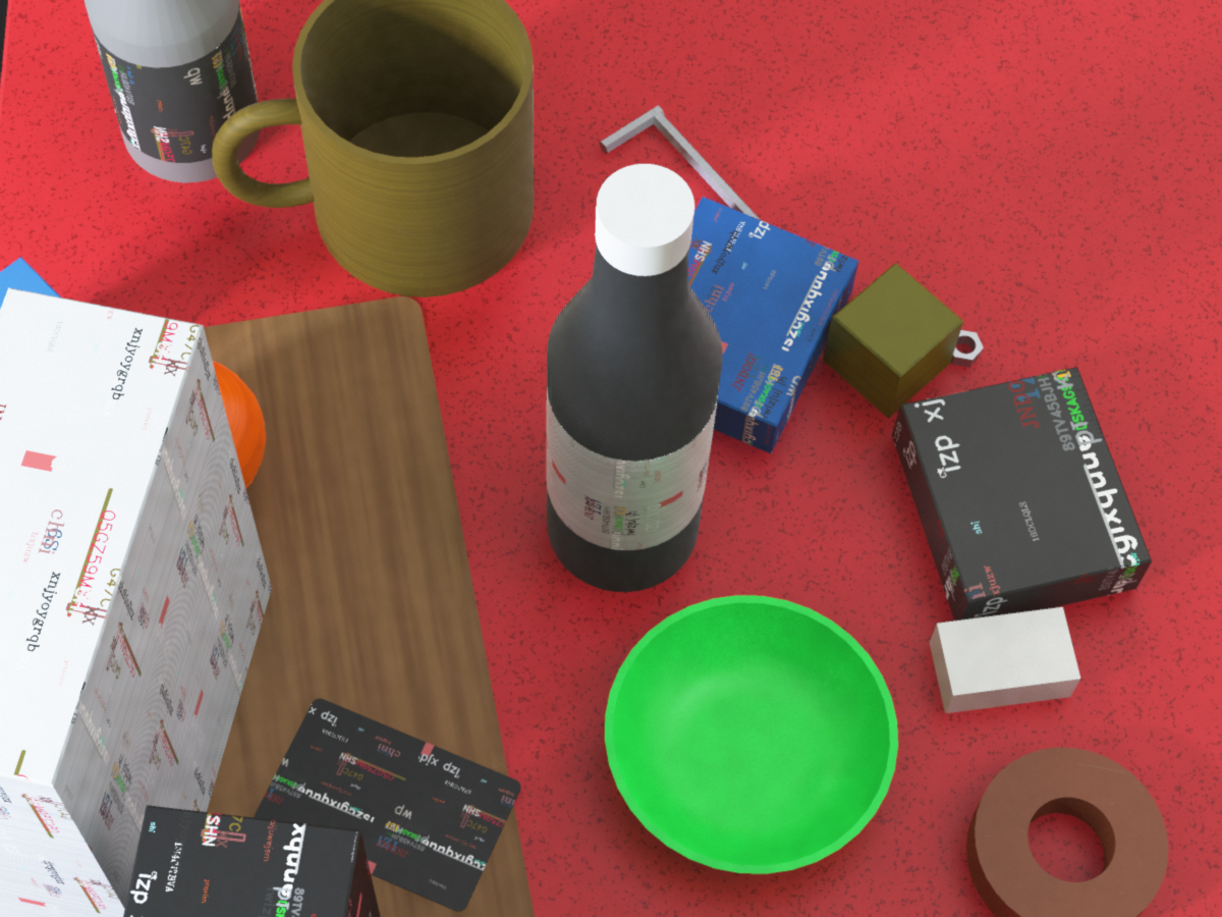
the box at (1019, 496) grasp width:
3 inches
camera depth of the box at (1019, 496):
36 inches
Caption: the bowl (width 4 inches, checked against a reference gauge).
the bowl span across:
4 inches
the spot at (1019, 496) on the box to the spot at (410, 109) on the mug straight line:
12 inches
